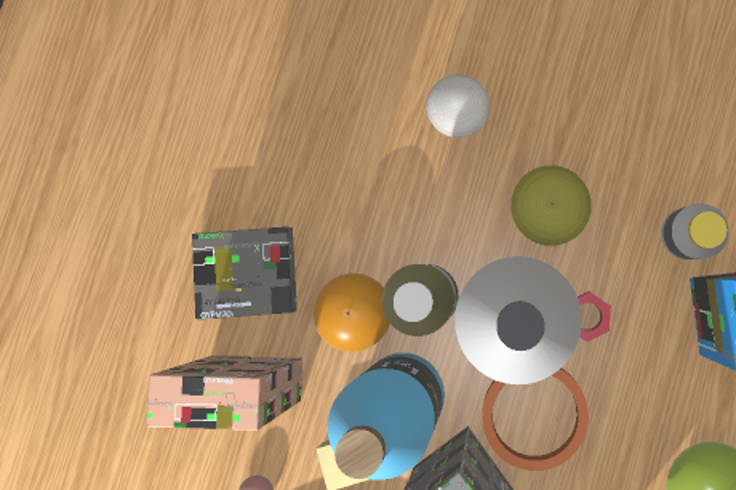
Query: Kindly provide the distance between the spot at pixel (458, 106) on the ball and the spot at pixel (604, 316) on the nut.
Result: 22.7 centimetres
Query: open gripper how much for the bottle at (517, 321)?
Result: 8.6 centimetres
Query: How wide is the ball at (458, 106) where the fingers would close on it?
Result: 5.4 centimetres
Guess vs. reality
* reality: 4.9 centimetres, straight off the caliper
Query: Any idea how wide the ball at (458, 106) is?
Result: 4.9 centimetres
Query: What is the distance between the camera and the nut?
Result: 86.4 centimetres
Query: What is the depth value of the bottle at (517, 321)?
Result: 60.1 centimetres
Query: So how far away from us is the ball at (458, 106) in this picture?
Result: 84.9 centimetres
